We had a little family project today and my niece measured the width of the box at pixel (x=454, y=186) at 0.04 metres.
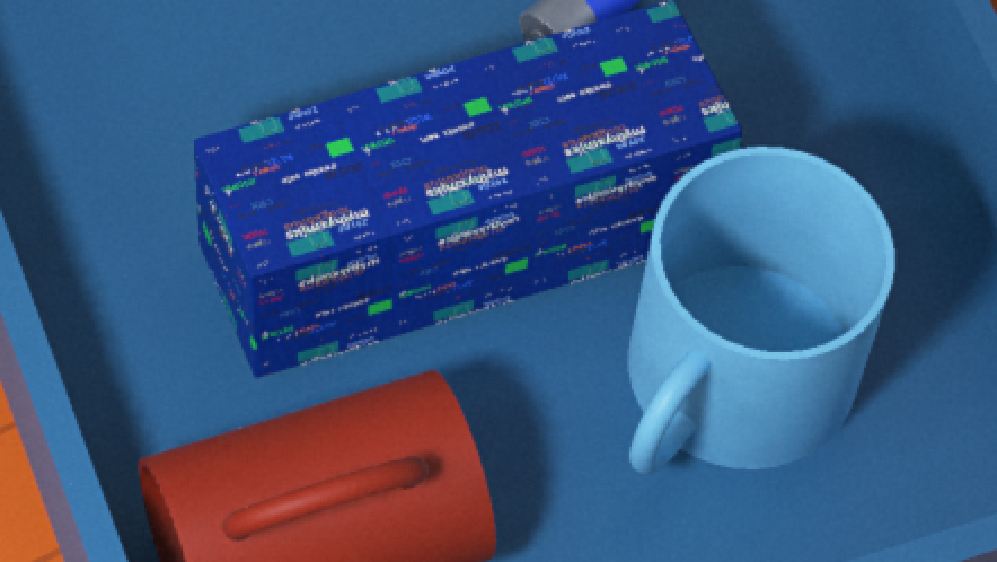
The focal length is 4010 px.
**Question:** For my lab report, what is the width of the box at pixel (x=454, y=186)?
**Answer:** The stated value is 0.04 metres.

